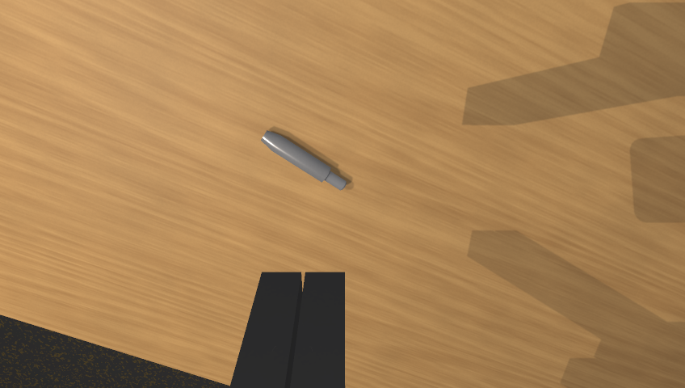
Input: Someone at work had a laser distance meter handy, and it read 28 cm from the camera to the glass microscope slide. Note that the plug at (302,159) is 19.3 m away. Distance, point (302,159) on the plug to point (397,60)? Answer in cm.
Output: 6.3 cm
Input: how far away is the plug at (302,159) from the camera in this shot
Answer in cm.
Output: That 19.3 m doesn't fit this picture. I'd estimate 19.3 cm.
